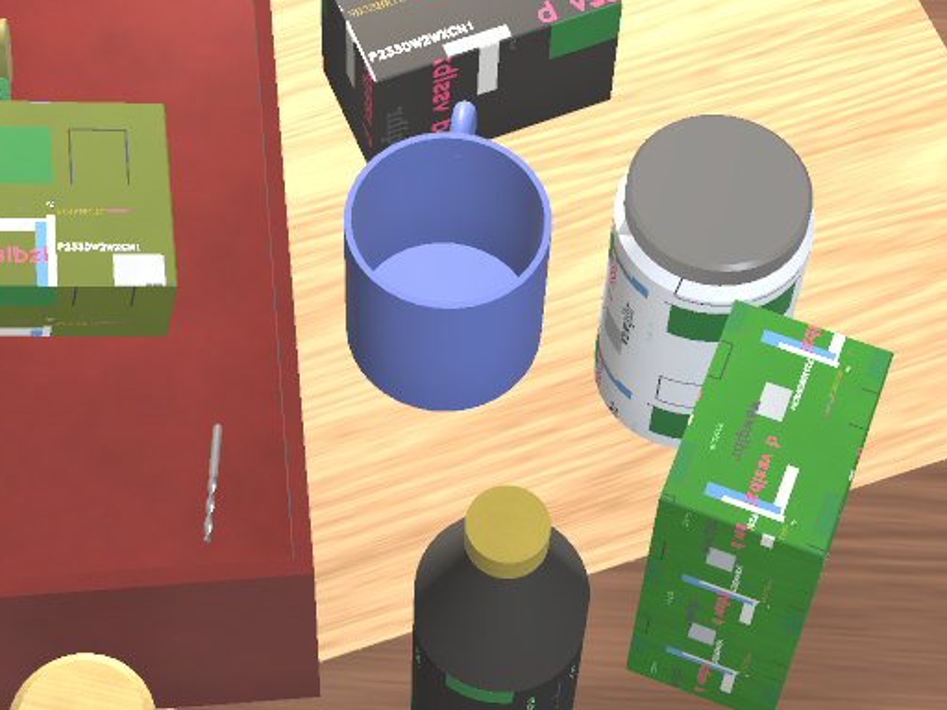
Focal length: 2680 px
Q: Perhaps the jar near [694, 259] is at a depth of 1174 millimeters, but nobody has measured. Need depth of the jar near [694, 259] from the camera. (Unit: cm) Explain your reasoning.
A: Actual span ≈ 7.7 cm
Edge pixels: (606, 257), (795, 305)
Apparent span = sqrt((795 - 606)^2 + (305 - 257)^2) = 195 px
Distance from the camera = focal length * actual span / apparent span = 2680 * 7.7 / 195 = 105.8 cm
